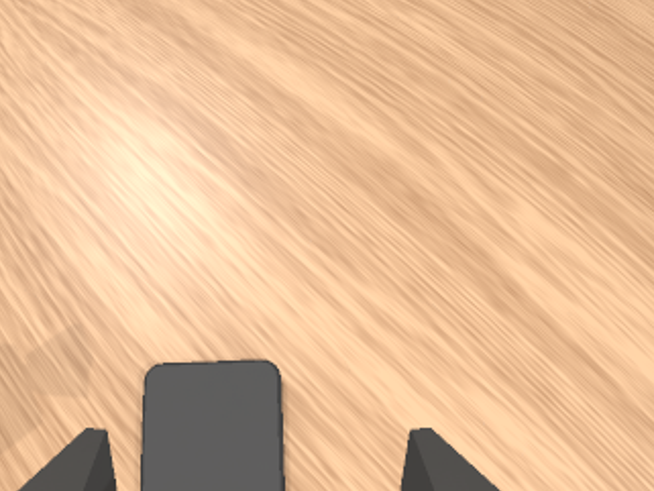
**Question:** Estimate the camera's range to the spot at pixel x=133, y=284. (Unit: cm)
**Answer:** 33.5cm.

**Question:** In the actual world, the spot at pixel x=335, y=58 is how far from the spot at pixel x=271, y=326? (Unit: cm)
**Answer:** 20.5cm.

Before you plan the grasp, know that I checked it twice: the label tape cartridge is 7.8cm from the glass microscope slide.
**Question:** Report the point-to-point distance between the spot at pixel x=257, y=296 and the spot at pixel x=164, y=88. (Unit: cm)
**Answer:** 17.7cm.

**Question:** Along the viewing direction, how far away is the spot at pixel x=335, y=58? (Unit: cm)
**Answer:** 41.7cm.

